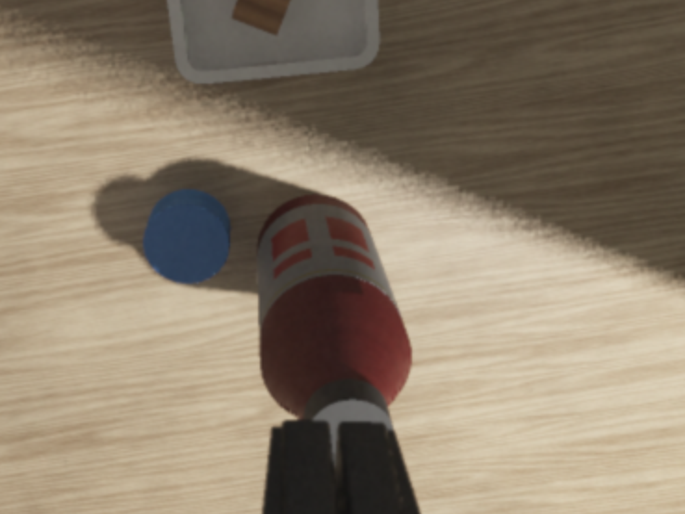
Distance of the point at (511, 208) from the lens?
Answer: 16.9 in
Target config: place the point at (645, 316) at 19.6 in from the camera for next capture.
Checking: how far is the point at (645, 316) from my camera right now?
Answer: 18.3 in
